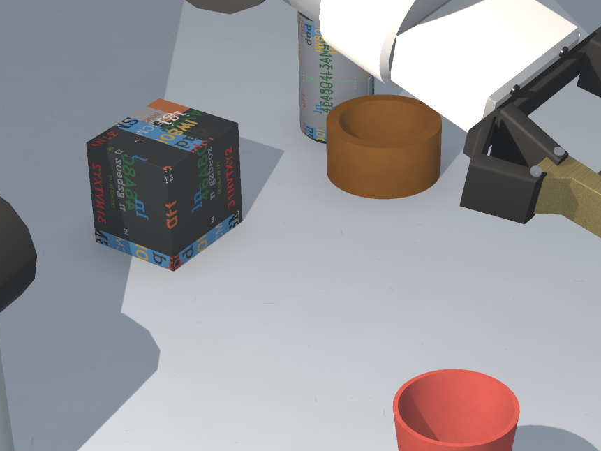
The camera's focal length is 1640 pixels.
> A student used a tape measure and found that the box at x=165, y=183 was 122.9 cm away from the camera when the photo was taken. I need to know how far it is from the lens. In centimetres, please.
122.9 cm.
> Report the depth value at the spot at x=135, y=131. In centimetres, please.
Approximately 127.4 cm.
